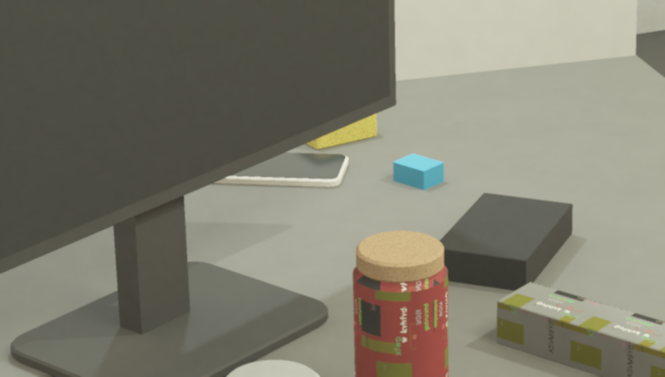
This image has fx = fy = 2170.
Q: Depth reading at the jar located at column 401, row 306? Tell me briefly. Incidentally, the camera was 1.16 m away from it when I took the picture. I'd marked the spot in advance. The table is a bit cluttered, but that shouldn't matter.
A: Measured from the camera, the jar located at column 401, row 306 is 1.16 m away.
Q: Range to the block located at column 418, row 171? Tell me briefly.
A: The block located at column 418, row 171 has a depth from the camera of 1.54 m.
